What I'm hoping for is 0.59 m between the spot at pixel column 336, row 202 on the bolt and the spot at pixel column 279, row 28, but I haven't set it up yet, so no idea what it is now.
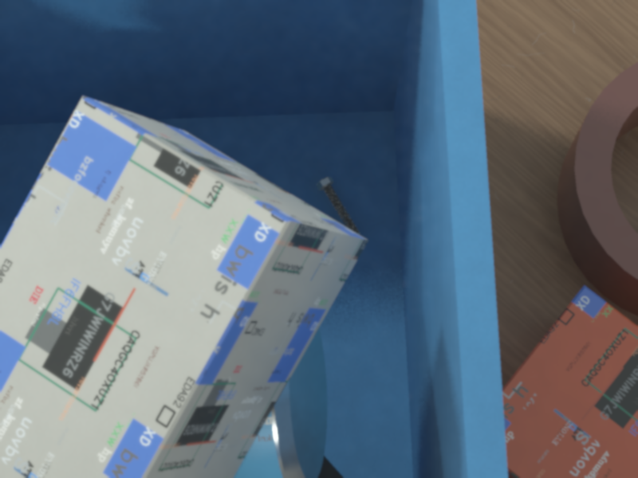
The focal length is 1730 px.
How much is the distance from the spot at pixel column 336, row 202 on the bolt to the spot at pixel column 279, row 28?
approx. 0.108 m
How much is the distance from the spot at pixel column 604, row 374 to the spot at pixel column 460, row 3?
approx. 0.189 m
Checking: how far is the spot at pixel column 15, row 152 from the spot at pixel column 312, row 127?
approx. 0.124 m
